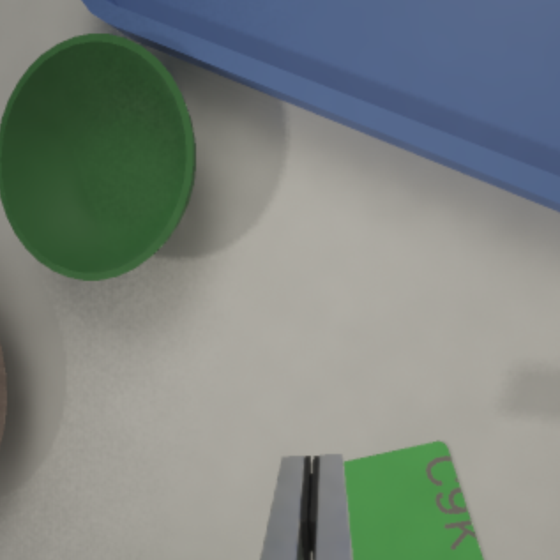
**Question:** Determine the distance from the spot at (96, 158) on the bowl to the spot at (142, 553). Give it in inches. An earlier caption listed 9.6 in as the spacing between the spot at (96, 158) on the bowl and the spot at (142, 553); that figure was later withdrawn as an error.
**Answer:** About 7 in.

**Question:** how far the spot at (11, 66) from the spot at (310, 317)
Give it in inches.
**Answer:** About 7.3 in.

